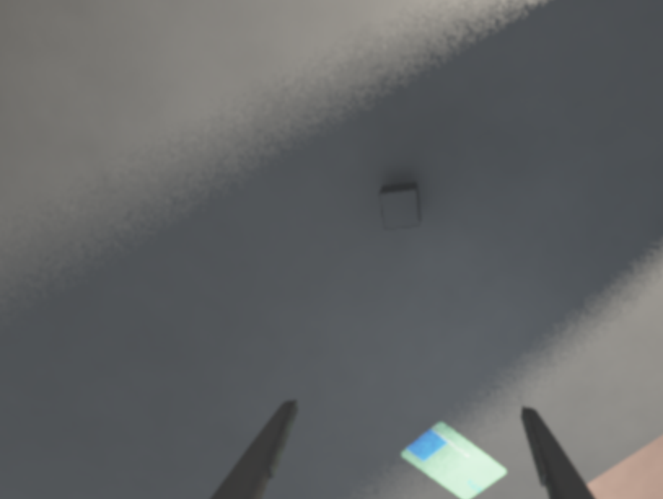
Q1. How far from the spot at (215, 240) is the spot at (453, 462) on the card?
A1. Around 27.9 cm.

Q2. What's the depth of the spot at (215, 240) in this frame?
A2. Around 38.3 cm.

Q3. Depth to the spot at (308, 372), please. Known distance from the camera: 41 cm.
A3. 41 cm.

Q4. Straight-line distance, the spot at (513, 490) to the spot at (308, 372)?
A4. Around 22.5 cm.

